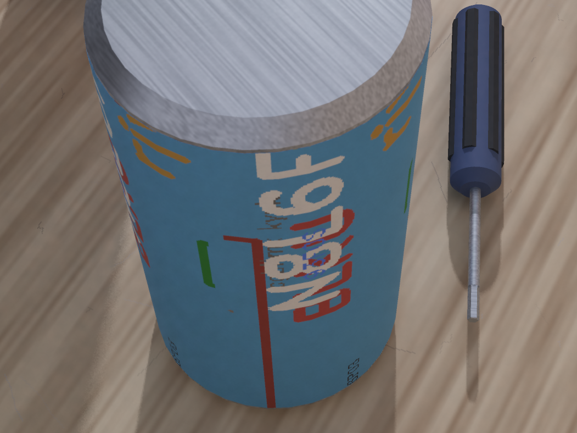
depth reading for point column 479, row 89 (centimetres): 33.2
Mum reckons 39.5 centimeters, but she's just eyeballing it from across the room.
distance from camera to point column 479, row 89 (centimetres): 33.2
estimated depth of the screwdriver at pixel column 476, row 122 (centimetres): 32.6
